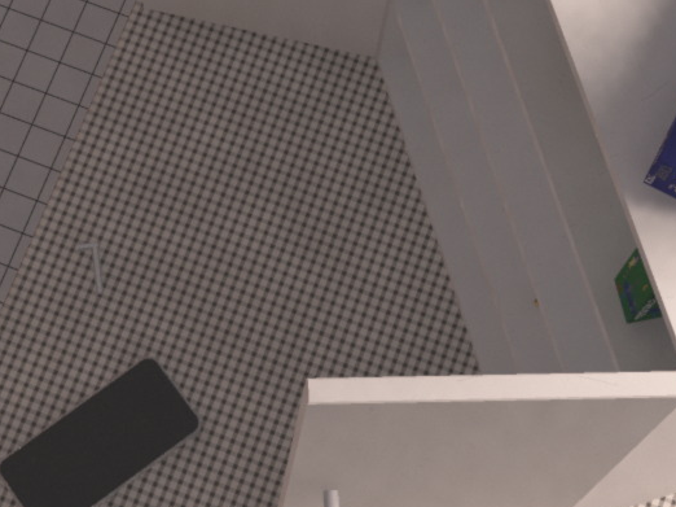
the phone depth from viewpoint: 1.63 metres
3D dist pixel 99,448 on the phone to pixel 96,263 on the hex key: 0.15 metres
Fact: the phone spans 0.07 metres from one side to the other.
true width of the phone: 0.07 metres
